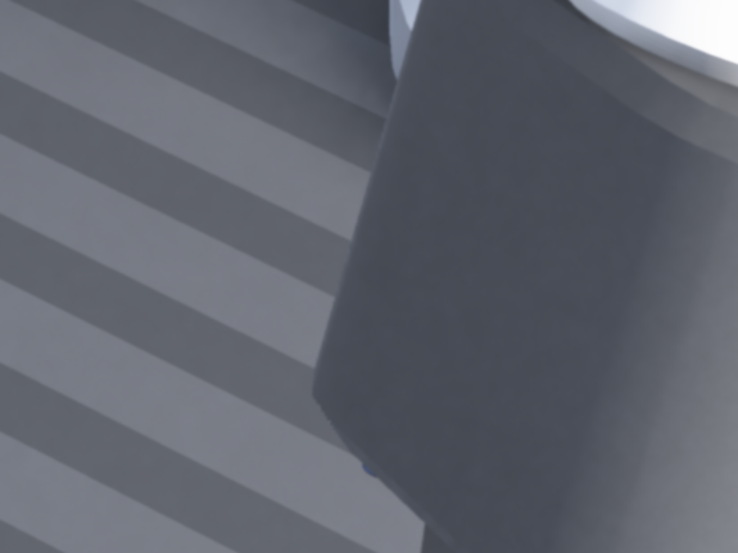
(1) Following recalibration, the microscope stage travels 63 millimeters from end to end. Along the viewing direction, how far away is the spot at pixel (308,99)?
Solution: 808 millimeters.
